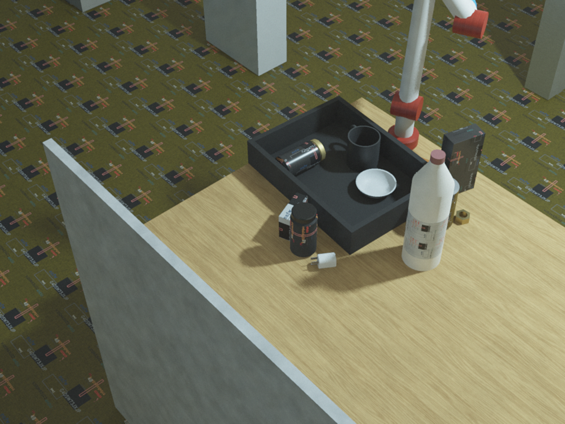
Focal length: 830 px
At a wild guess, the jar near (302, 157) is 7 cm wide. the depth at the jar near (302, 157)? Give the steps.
True span ≈ 6.1 cm
Edges: (296, 147), (307, 169)
Span in pixels = √((307 - 296)² + (169 - 147)²) = 25 px
Distance from the camera = focal length × true span / span in pixels = 830 × 6.1 / 25 = 202.5 cm
